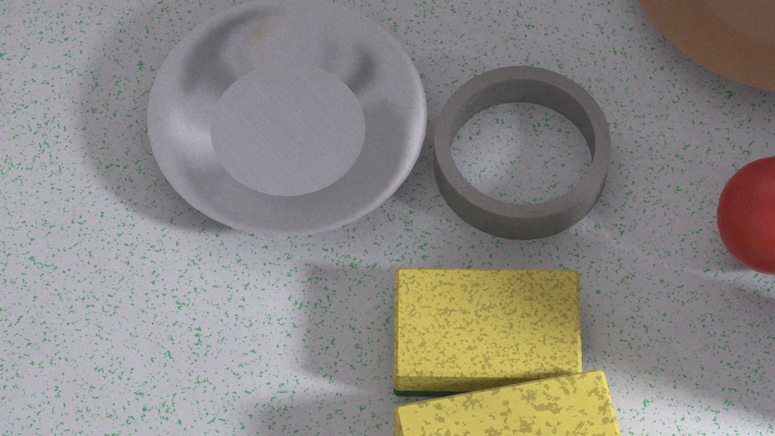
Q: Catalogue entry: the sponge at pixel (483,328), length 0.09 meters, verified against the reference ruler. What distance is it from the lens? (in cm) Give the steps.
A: True size ≈ 9.0 cm, as given
Edges: (394, 332), (580, 332)
Size in pixels = 580 - 394 = 186 px
Focal length ≈ 2650 px
Distance from the camera = focal length * true size / size in pixels = 2650 * 9.0 / 186 = 128.2 cm
